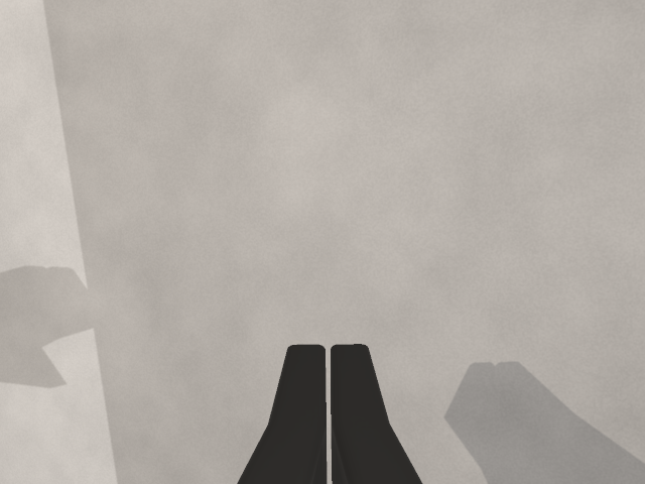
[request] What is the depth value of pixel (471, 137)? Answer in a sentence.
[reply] Its depth is about 0.138 meters.
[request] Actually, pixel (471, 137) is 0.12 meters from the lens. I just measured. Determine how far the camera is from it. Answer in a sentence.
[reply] That's 0.12 meters.
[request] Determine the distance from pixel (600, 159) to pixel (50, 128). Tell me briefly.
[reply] 0.167 meters
